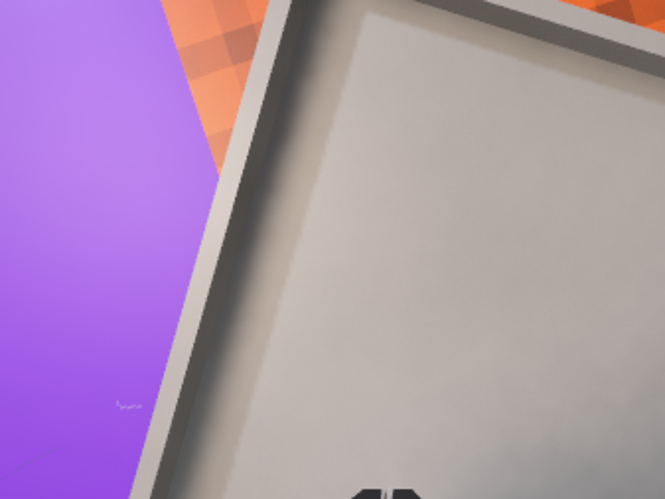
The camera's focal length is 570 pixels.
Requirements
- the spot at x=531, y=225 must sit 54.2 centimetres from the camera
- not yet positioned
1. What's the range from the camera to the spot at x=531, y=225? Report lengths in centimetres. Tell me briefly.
Close to 15.1 centimetres.
